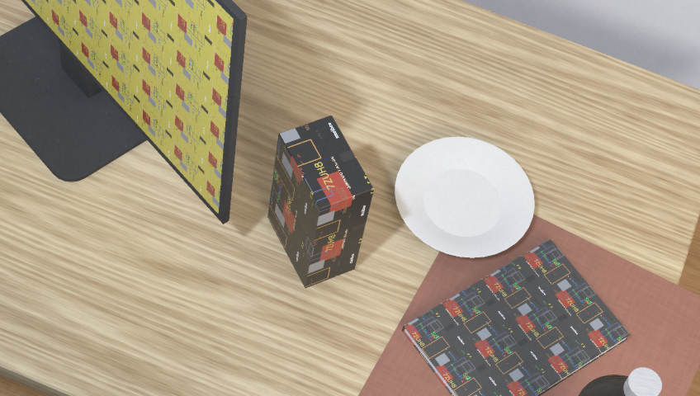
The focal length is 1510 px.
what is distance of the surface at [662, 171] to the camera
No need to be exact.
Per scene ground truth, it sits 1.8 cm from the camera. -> 1.8 cm can't be right. It looks like about 1.8 meters.
